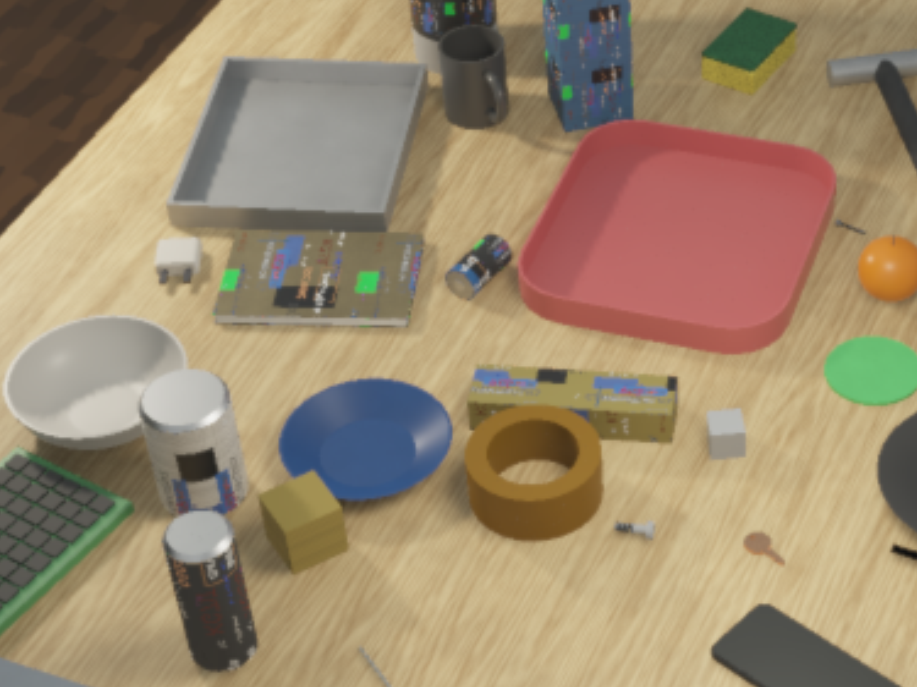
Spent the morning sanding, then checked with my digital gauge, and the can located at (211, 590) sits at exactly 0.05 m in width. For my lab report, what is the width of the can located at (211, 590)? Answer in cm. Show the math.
True size ~ 5.0 cm (your figure)
There's nothing to calculate: the width is 5.0 cm.
